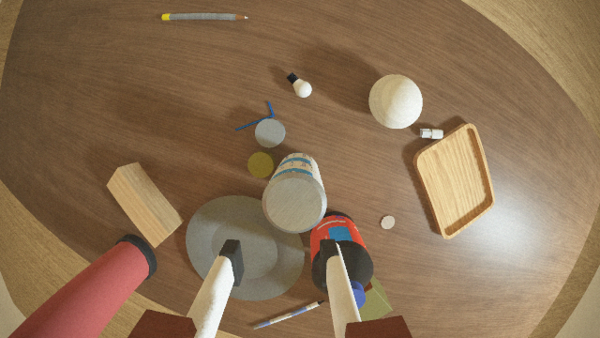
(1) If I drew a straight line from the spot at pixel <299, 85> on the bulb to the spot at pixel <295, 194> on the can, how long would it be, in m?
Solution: 0.153
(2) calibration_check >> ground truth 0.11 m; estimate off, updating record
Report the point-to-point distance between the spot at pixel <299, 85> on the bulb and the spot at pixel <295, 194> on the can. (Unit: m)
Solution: 0.11
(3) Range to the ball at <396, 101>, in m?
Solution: 0.173
